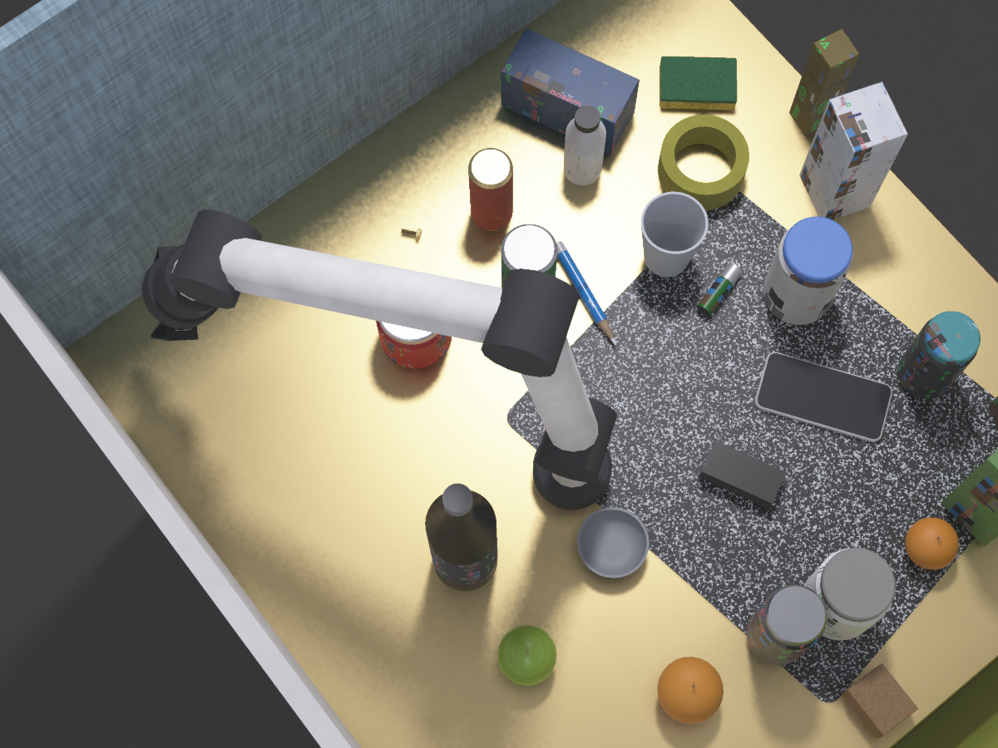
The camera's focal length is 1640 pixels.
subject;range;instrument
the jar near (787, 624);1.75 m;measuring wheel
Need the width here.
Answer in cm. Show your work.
Depth ≈ 175.0 cm, as given
Edge pixels: (763, 602), (809, 647)
Size in pixels = √((809 − 763)² + (647 − 602)²) = 64 px
Actual size = depth × size in pixels / focal length = 175.0 × 64 / 1640 = 6.8 cm
